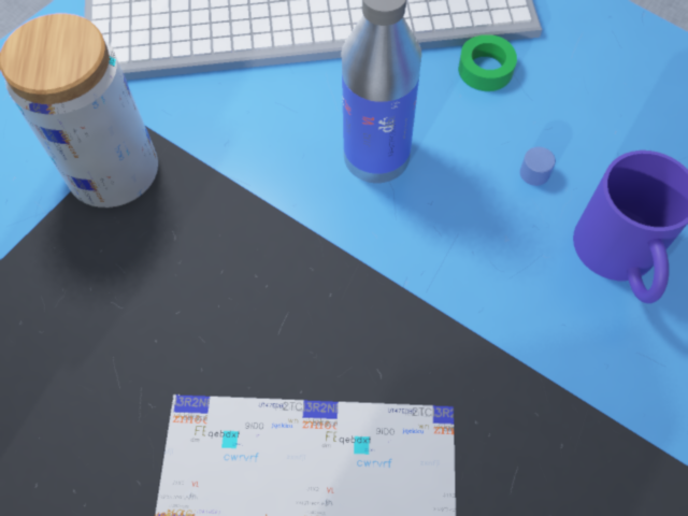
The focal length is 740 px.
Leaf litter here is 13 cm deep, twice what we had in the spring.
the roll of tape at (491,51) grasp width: 5 cm.
